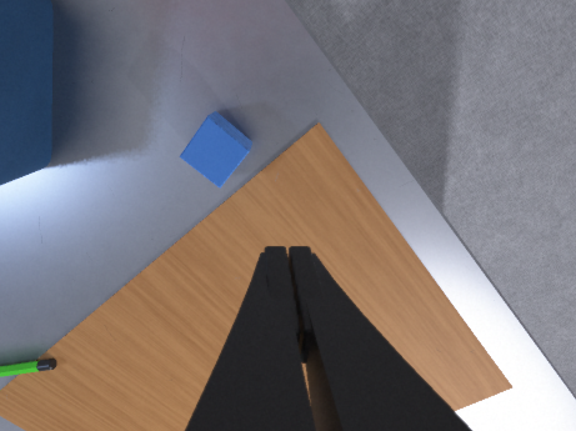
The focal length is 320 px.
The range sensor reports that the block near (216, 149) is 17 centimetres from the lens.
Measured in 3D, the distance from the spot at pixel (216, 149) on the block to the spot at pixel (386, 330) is 18.7 centimetres.
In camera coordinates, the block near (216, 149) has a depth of 17 centimetres.
